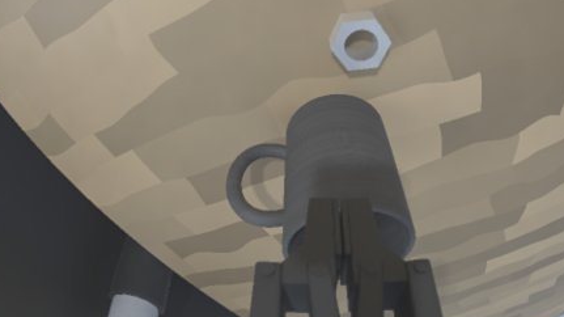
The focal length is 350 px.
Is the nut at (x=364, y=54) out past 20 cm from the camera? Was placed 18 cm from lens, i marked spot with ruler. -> nope
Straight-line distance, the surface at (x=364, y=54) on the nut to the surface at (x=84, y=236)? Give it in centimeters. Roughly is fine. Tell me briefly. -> I get 47 cm.
